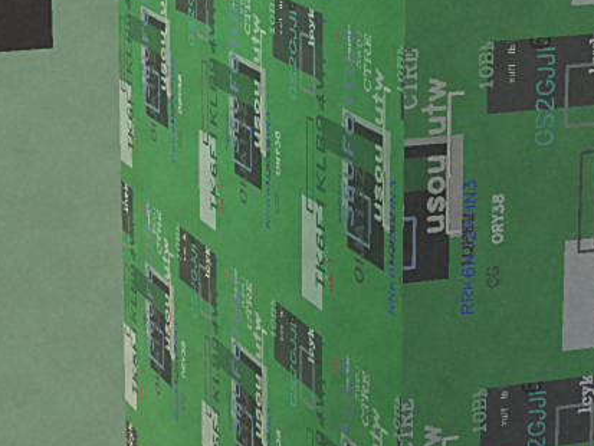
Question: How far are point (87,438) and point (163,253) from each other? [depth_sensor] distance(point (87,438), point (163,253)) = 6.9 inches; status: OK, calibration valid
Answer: 6.9 inches

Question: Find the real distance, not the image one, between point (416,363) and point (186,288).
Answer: 3.2 inches

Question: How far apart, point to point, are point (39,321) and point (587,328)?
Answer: 4.5 inches

